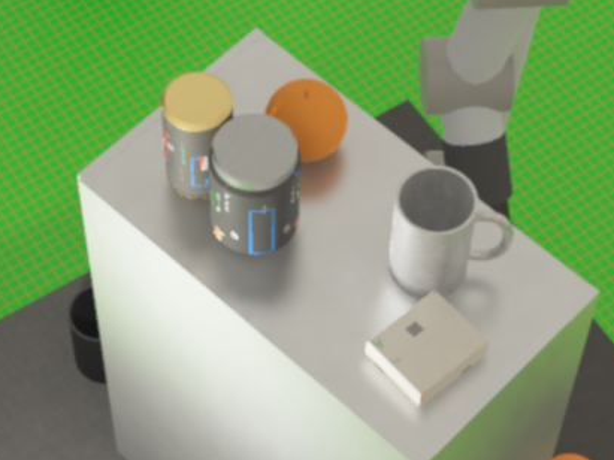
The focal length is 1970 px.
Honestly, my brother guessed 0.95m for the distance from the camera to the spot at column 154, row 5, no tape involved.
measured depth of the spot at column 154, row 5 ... 3.84m.
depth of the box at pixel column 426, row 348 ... 1.77m.
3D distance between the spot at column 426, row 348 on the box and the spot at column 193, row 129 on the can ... 0.29m.
